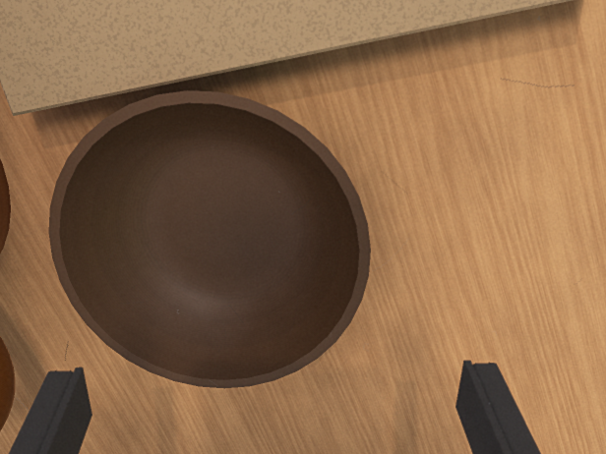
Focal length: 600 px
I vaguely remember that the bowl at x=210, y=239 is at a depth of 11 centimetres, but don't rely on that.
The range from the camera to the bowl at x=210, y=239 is 18.5 centimetres.
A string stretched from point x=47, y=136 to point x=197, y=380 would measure 8.6 centimetres.
